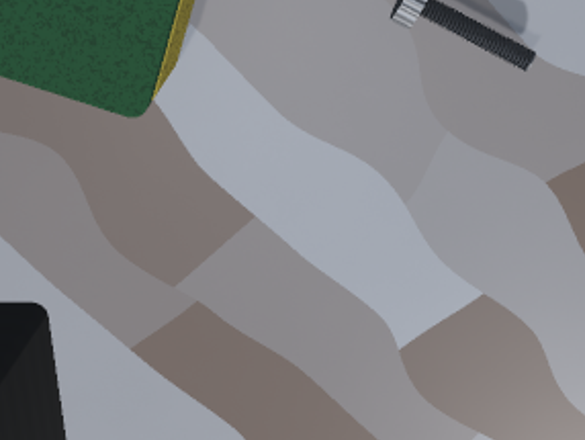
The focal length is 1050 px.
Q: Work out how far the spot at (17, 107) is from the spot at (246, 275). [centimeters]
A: Roughly 6.5 cm
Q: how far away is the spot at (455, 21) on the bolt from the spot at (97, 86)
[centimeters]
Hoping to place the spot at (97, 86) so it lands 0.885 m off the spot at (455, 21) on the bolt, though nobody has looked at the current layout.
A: Roughly 7.3 cm
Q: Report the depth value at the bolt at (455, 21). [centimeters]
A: Roughly 21.6 cm
